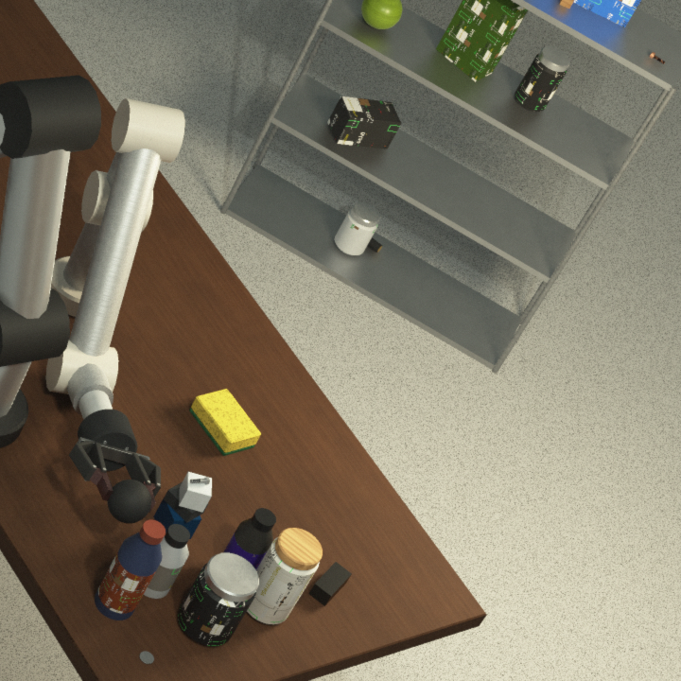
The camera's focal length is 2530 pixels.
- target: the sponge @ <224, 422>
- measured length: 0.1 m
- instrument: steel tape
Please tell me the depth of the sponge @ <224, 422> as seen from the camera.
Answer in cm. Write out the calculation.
Real size ≈ 10.0 cm (from the question)
Endpoints: (204, 395), (245, 449)
Size in pixels = √((245 - 204)² + (449 - 395)²) = 68 px
Depth = focal length × real size / size in pixels = 2530 × 10.0 / 68 = 372.1 cm
